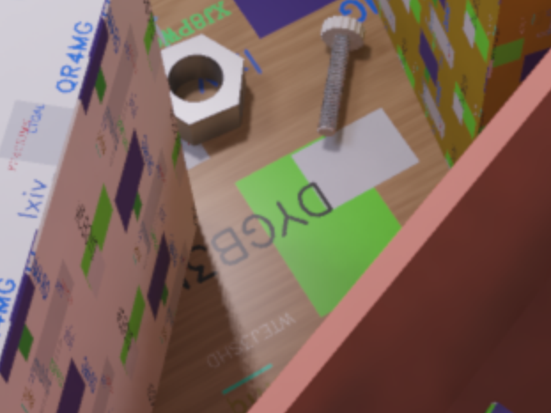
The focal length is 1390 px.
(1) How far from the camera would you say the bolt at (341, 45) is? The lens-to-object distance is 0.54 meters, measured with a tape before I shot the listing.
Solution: 0.54 meters.
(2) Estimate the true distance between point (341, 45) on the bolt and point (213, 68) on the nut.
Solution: 0.05 meters.
